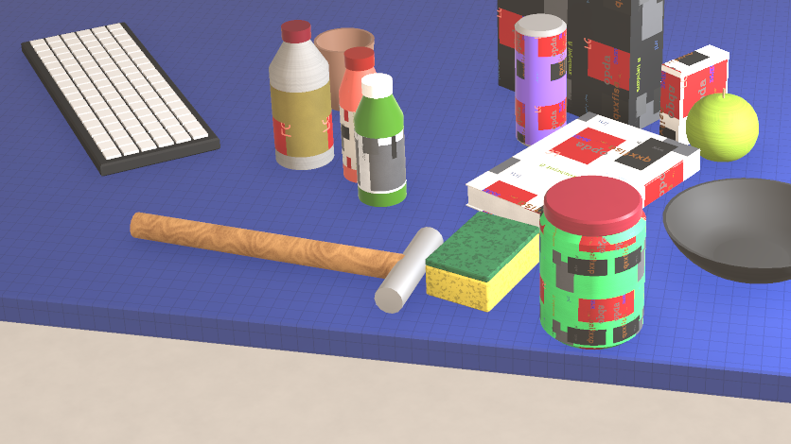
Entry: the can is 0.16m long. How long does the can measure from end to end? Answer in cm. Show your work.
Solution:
Physical size = 16.0 cm (your figure)
No estimate is needed, so the answer is 16.0 cm.
